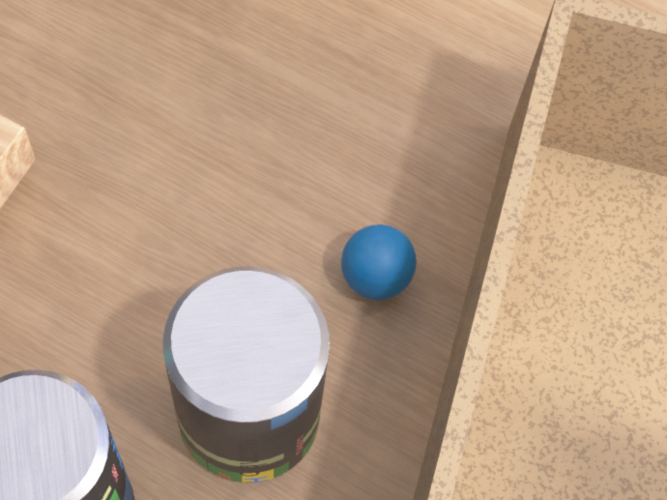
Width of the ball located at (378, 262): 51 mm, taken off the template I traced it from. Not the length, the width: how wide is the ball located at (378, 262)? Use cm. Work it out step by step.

Physical size ≈ 5.1 cm (from the question)
There's nothing to calculate: the width is 5.1 cm.
